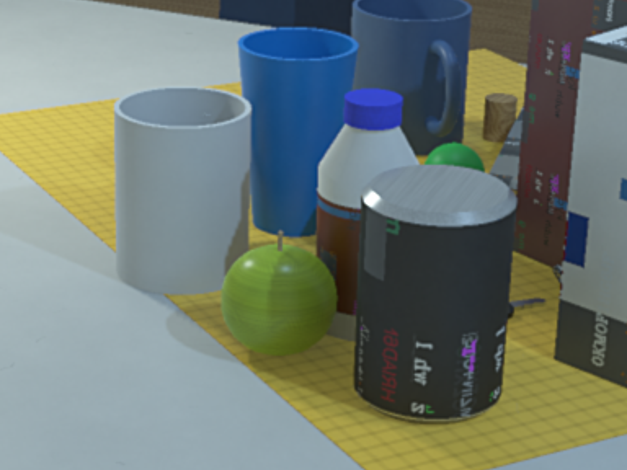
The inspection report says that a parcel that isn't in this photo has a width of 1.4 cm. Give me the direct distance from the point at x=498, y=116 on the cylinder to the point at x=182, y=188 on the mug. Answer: roughly 34.8 cm
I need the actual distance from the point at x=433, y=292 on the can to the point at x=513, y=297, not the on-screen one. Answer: roughly 18.5 cm
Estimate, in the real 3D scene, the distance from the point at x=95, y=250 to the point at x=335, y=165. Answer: roughly 19.9 cm
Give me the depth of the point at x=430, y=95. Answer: roughly 121.7 cm
